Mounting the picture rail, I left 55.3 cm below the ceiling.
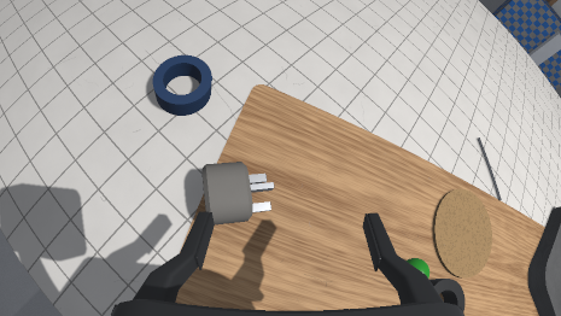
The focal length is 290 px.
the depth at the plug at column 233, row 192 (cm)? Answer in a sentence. It's about 18.5 cm away.
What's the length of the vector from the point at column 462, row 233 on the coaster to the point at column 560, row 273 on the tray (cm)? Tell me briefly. Around 27 cm.
